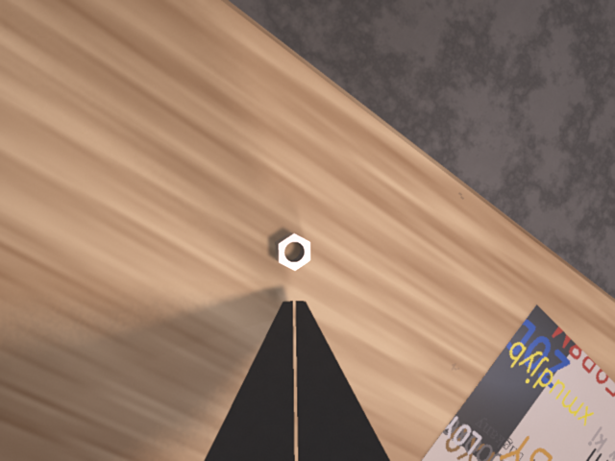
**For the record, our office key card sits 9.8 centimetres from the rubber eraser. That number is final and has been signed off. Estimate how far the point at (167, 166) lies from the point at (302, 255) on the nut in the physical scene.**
It comes to 4.7 centimetres.

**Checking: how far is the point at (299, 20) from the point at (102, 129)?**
approx 91.4 centimetres

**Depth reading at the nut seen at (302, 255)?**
Close to 15.3 centimetres.

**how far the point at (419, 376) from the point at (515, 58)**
Straight line: 112.2 centimetres.

